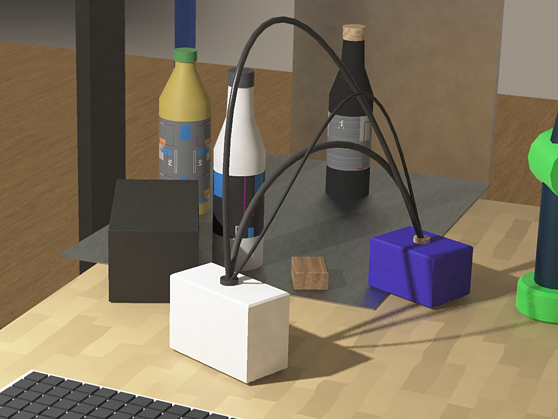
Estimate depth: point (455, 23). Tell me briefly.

Depth: 3.81 m.

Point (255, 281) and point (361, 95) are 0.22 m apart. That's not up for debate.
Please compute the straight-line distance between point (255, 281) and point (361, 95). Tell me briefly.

0.22 m

